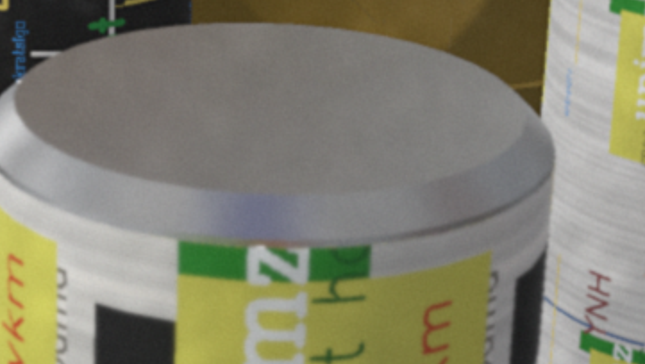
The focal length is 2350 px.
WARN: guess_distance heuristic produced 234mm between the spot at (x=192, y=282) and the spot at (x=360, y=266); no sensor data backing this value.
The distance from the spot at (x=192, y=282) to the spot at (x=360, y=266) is 20mm.
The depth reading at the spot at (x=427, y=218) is 277mm.
